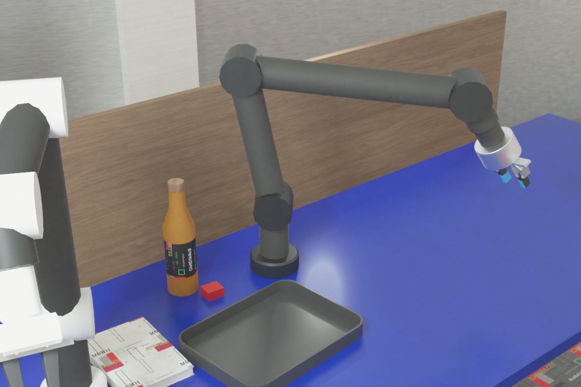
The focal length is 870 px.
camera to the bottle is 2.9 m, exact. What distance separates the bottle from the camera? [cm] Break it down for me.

Depth = 290.0 cm, as given
No estimate is needed, so the answer is 290.0 cm.
